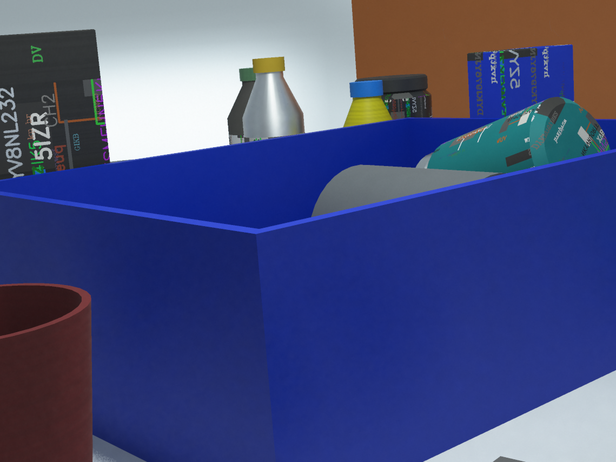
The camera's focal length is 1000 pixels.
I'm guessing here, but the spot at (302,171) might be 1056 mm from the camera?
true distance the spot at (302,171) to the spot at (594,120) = 236 mm
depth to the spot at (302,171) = 772 mm
